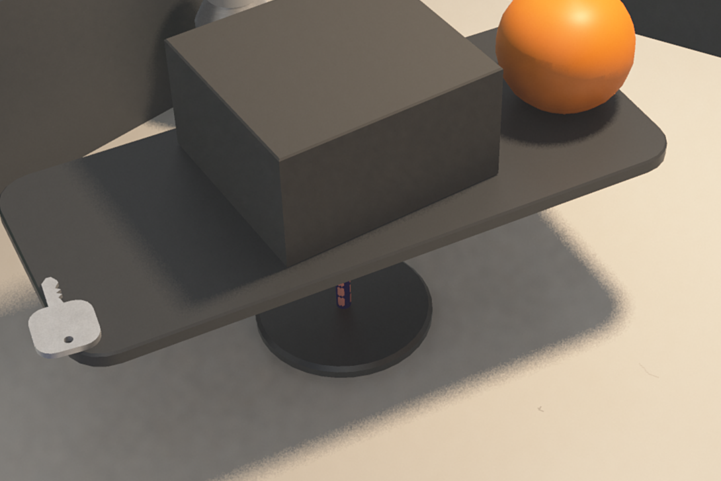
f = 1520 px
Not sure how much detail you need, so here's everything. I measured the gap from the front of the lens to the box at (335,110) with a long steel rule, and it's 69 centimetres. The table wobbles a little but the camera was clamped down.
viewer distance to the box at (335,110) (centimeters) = 69
